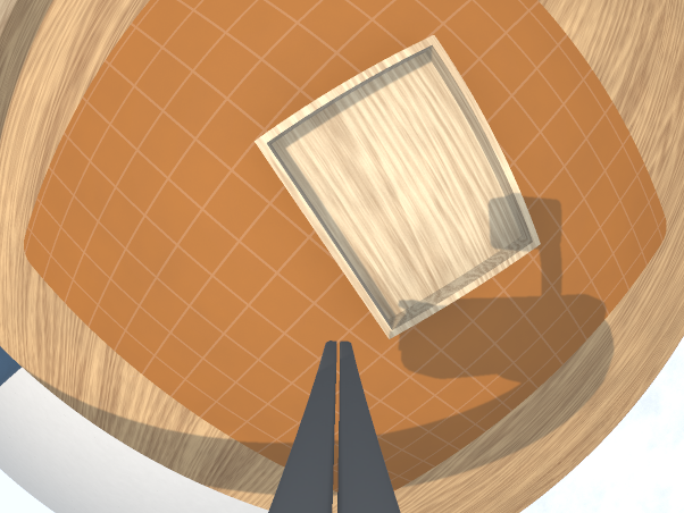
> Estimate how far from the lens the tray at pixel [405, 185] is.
It's about 16.2 centimetres away.
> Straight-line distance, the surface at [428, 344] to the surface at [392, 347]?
roughly 2.3 centimetres
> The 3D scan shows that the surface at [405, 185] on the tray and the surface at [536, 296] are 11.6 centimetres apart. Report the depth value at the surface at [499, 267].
The depth is 16.3 centimetres.
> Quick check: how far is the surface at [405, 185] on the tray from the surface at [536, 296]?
No need to estimate: it's 11.6 centimetres.
